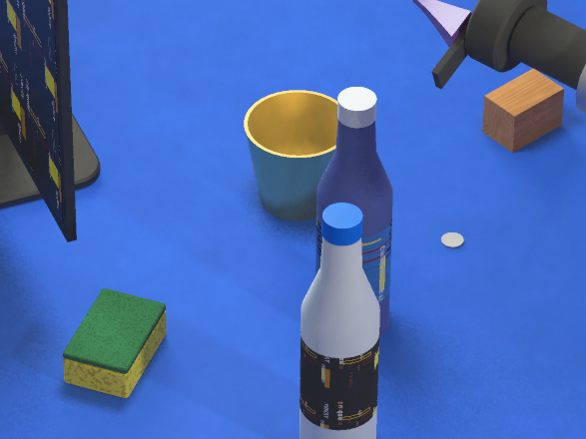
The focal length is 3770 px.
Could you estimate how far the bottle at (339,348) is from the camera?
2.84 metres
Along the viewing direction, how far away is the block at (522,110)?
3.2 metres
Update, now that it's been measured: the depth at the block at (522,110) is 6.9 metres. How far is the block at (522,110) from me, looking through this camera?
6.9 metres
